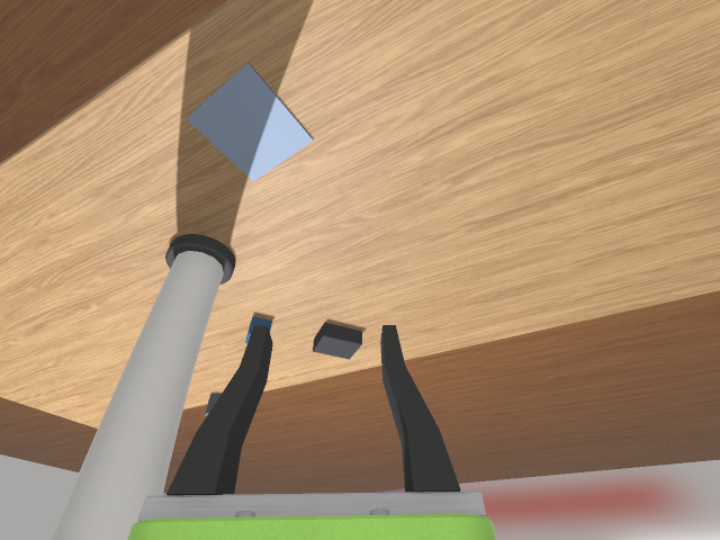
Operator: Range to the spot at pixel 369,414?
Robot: It's about 264.9 cm away.
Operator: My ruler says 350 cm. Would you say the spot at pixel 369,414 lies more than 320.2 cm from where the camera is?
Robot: yes
